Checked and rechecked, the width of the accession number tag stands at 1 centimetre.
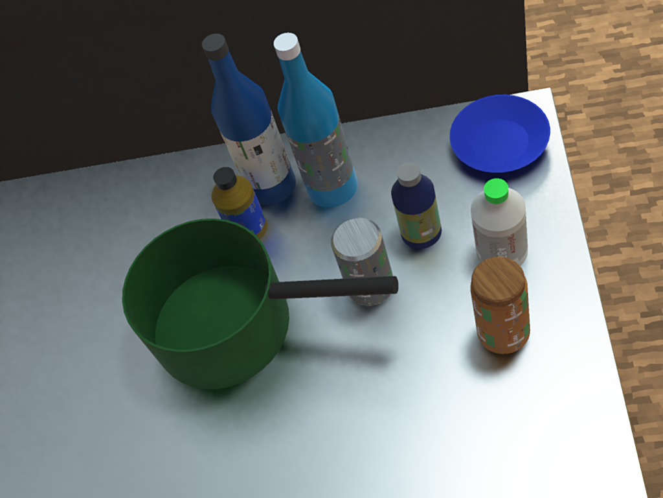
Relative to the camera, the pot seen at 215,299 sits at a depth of 140.5 centimetres.
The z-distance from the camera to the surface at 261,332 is 128.1 centimetres.
